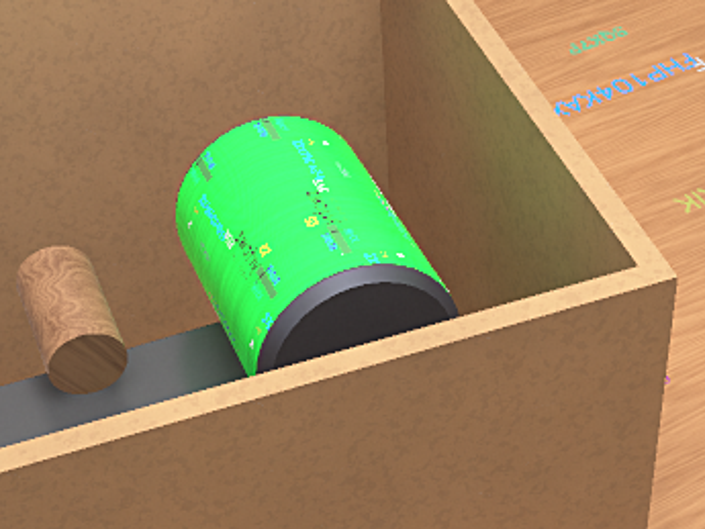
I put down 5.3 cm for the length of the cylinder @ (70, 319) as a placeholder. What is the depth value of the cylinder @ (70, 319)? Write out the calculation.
Actual span ≈ 5.7 cm
Opposite edges: (45, 248), (97, 392)
Apparent span = √((97 − 45)² + (392 − 248)²) = 153 px
Focal length ≈ 1690 px
Distance from the camera = focal length × actual span ÷ apparent span = 1690 × 5.7 ÷ 153 = 63.0 cm
